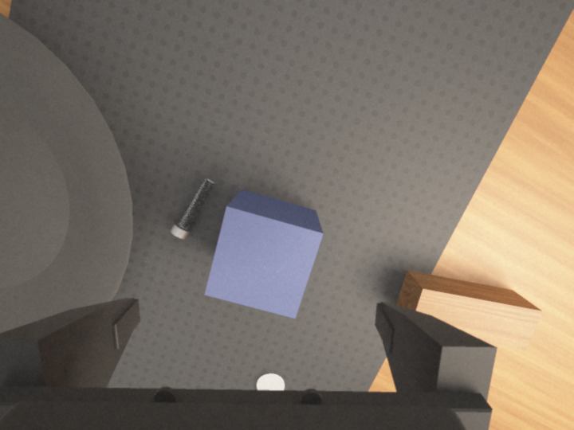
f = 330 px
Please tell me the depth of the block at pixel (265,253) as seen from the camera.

7.6 inches

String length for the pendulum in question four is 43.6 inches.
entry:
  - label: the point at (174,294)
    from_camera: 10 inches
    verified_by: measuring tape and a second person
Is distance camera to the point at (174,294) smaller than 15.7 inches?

yes

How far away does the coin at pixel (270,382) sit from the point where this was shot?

10.7 inches

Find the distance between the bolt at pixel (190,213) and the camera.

9 inches

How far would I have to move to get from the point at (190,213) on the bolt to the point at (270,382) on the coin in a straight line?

6.1 inches

